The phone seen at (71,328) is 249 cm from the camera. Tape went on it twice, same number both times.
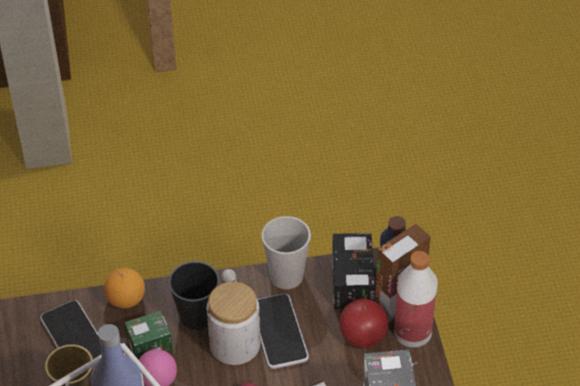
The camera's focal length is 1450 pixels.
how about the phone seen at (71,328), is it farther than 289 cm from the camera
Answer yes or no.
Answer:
no
